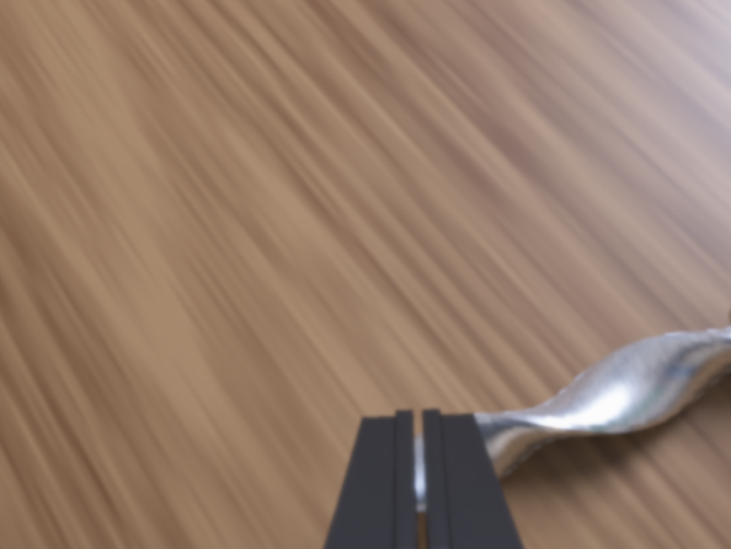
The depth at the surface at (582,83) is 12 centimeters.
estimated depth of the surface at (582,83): 12 centimeters
